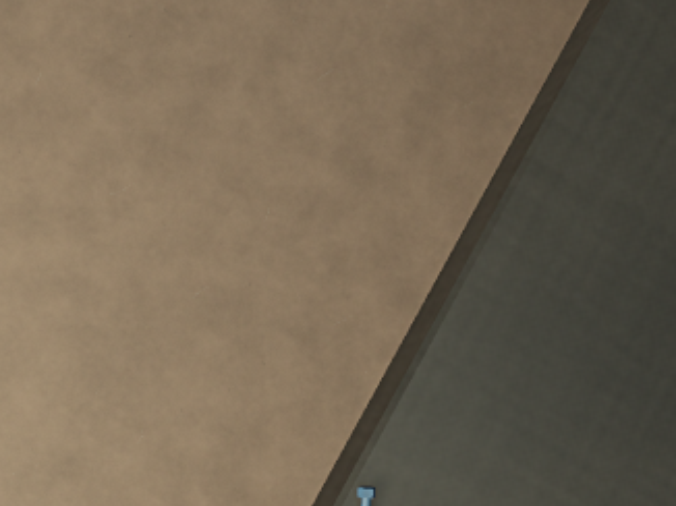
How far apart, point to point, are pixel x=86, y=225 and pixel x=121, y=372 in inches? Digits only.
7.1

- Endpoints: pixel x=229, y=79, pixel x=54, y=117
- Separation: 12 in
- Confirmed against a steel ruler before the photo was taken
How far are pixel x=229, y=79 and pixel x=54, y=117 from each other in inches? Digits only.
12

